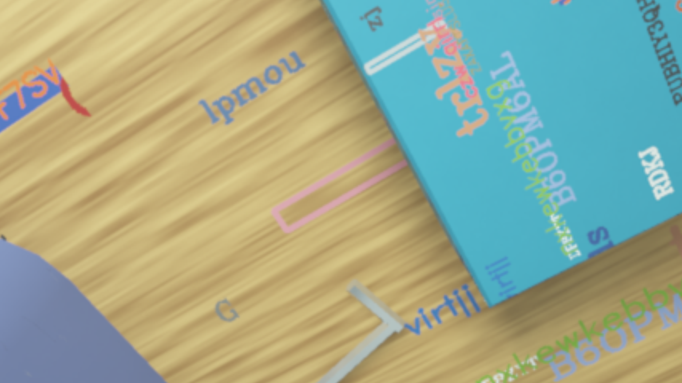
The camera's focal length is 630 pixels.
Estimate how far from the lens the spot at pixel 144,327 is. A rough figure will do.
17 centimetres
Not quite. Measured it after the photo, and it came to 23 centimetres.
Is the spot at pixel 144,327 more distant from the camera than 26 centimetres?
no
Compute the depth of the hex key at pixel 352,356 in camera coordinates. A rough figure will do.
23 centimetres
